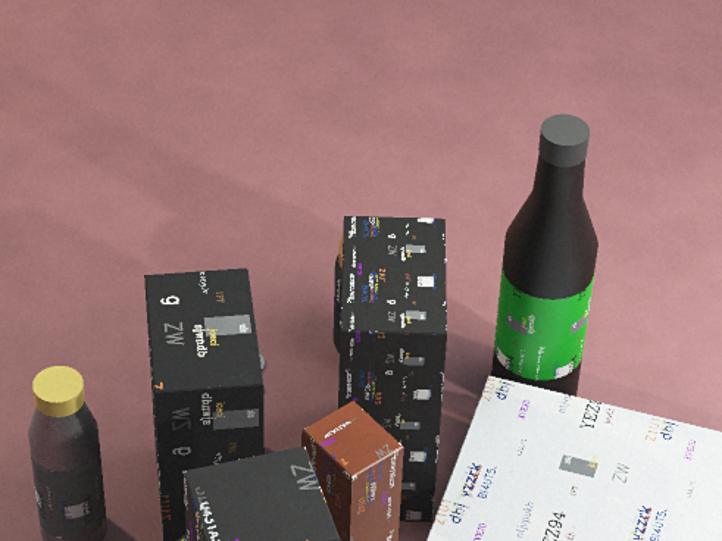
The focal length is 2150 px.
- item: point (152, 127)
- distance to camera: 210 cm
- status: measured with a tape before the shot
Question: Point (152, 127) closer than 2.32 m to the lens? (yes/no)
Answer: yes

